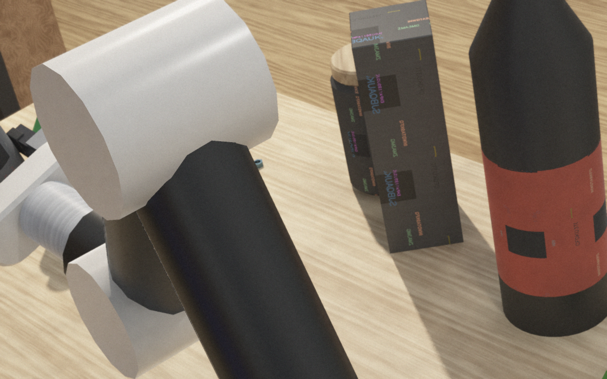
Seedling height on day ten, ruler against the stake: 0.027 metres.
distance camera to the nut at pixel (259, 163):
1.333 metres
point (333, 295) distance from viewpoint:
1.137 metres
